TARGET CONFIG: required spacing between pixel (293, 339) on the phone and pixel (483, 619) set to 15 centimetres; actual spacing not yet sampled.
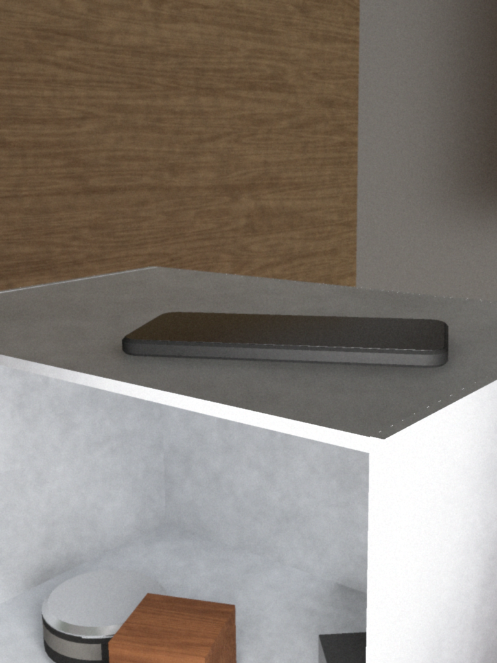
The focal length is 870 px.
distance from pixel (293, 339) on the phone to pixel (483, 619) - 15.6 centimetres.
